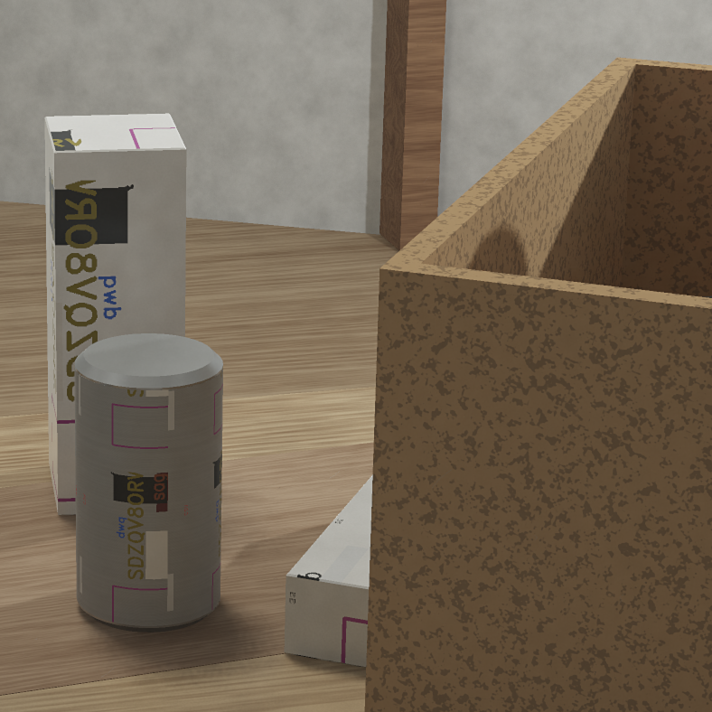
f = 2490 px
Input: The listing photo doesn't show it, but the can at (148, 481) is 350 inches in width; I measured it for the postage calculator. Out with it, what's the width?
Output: Roughly 2.5 inches. The 350 inches figure must have the wrong number or unit.
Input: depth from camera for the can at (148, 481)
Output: 42.8 inches
